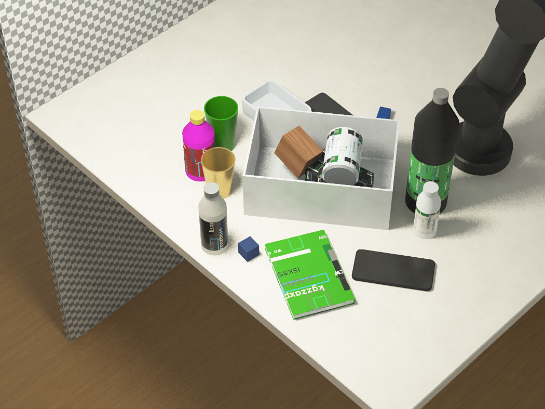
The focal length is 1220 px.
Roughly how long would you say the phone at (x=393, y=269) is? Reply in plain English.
Roughly 0.16m.
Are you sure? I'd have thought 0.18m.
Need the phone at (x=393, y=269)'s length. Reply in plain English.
That's around 0.16m.
